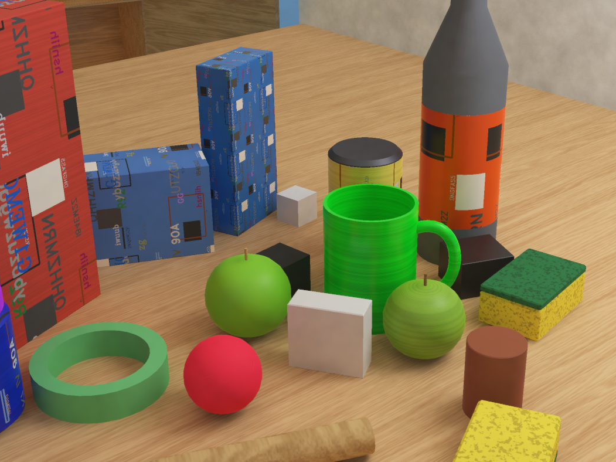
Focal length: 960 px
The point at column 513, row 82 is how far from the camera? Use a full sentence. The camera depth at the point at column 513, row 82 is 143.6 cm.
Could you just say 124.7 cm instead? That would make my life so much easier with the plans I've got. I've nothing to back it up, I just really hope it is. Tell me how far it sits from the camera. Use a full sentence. The distance from the camera to the point at column 513, row 82 is 143.6 cm.
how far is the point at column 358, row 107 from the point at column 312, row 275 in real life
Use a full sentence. The segment joining the point at column 312, row 275 and the point at column 358, row 107 has a length of 49.8 cm.
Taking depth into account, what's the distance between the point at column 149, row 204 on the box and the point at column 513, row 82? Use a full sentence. The vector from the point at column 149, row 204 on the box to the point at column 513, row 82 has a length of 72.9 cm.
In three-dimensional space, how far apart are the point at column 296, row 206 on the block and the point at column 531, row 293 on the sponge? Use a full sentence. The segment joining the point at column 296, row 206 on the block and the point at column 531, row 293 on the sponge has a length of 28.7 cm.
